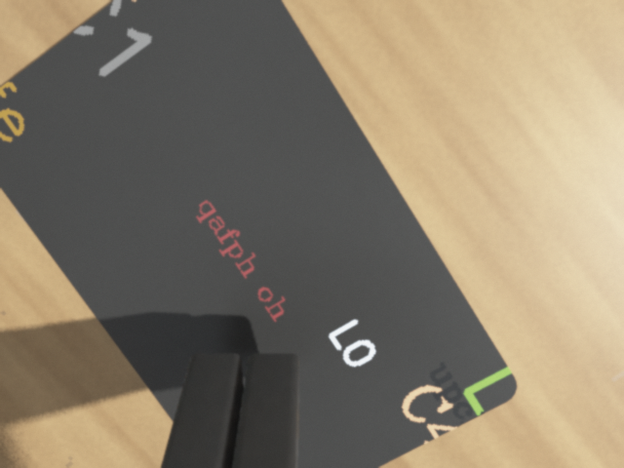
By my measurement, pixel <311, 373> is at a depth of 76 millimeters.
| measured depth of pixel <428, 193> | 70 millimeters |
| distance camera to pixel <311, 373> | 76 millimeters |
